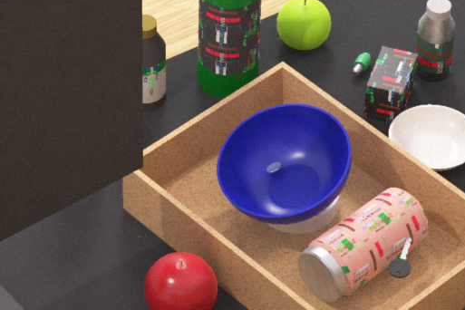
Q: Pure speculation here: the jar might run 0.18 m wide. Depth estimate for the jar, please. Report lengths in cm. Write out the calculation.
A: Actual span ~ 7.2 cm
Opposite edges: (344, 218), (381, 270)
Span in pixels = sqrt((381 - 344)**2 + (270 - 218)**2) = 64 px
Focal length ~ 2430 px
Depth = focal length * actual span / span in pixels = 2430 * 7.2 / 64 = 273.4 cm
